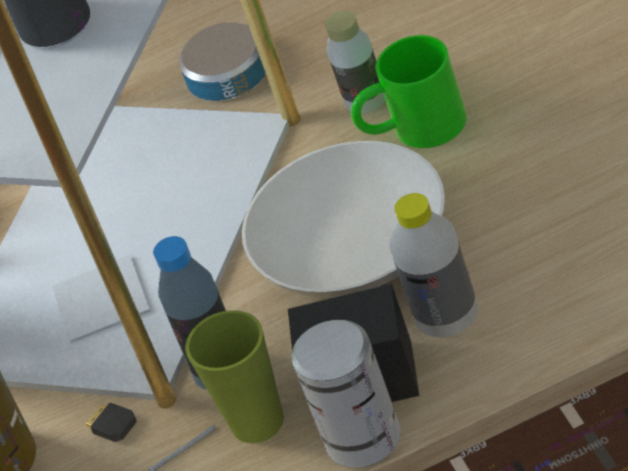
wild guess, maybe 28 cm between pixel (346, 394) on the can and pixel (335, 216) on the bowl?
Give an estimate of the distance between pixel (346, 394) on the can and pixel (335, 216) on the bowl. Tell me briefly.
About 32 cm, straight-line.

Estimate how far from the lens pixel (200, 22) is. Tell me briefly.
283 cm, roughly.

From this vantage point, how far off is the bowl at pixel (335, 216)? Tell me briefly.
About 258 cm from the camera.

